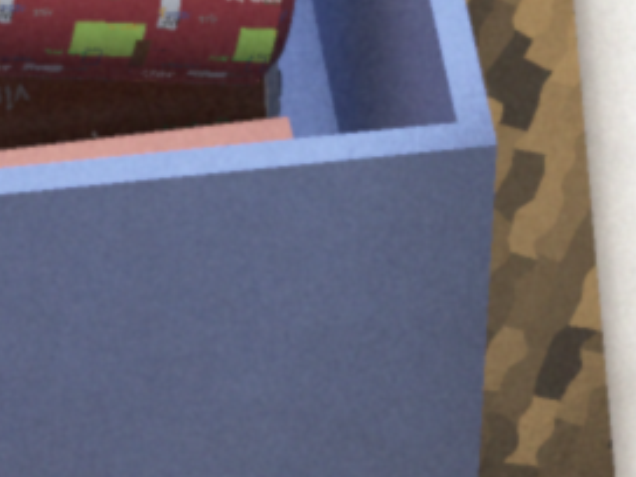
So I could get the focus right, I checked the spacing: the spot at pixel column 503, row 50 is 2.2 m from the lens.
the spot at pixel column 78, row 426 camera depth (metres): 1.97
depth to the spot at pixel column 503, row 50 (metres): 2.2
